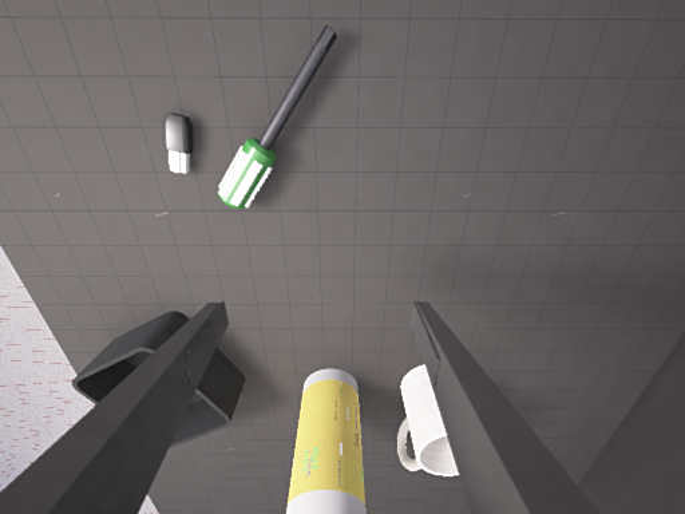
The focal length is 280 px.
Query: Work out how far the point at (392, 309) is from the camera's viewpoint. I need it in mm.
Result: 287 mm.
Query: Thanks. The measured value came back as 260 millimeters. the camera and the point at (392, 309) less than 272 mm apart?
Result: Yes.
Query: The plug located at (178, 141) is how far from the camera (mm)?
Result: 185 mm.
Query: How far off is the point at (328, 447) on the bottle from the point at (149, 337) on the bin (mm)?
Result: 169 mm.
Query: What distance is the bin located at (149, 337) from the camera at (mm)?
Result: 227 mm.
